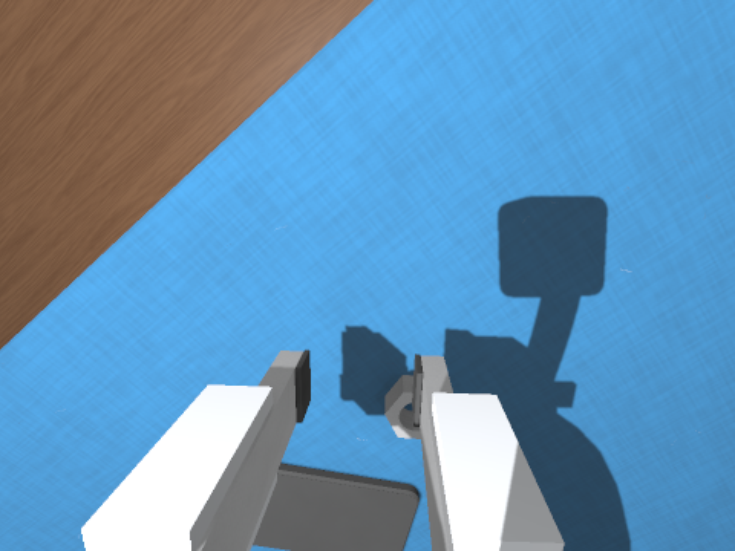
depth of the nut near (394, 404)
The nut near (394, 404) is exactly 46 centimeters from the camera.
46 centimeters
